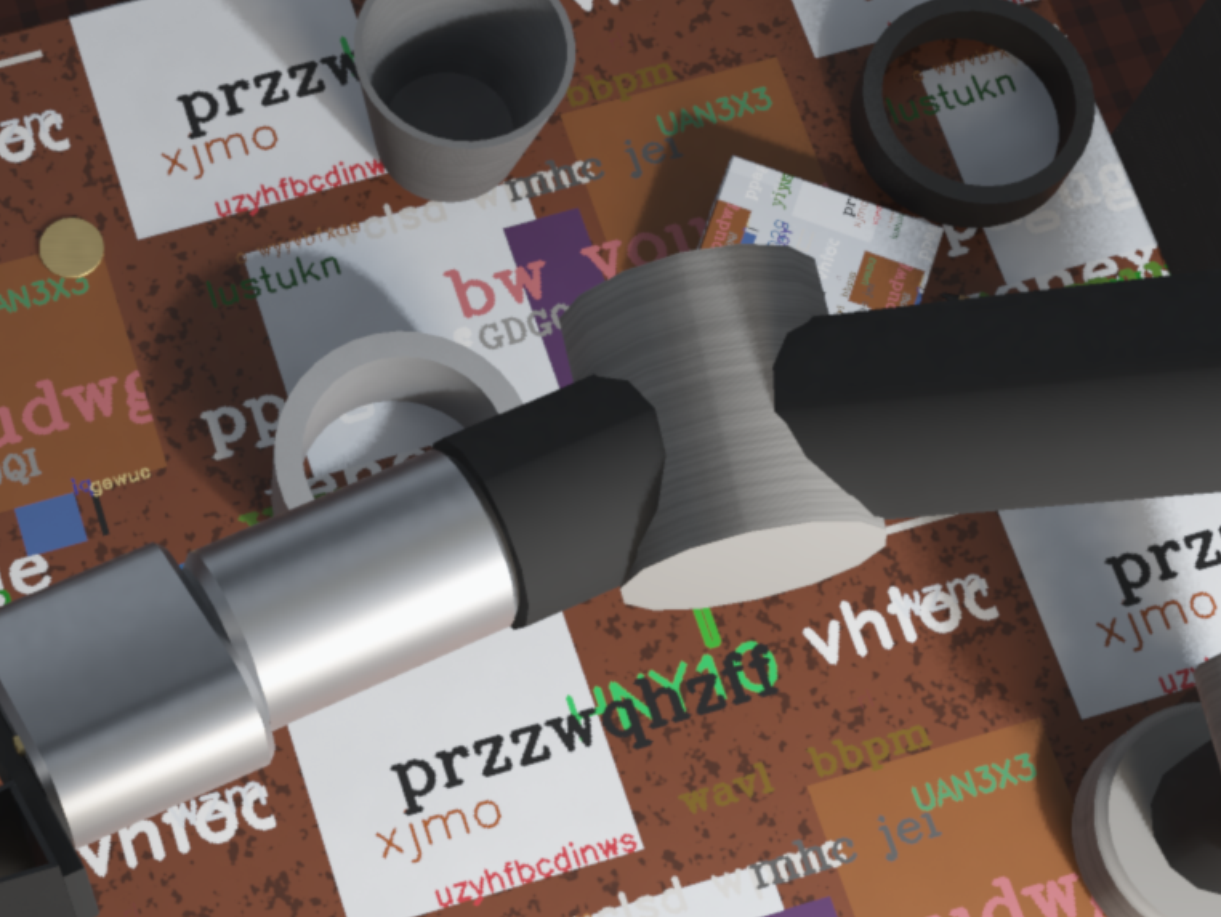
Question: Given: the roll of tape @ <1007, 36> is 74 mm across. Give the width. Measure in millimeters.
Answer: 74 mm

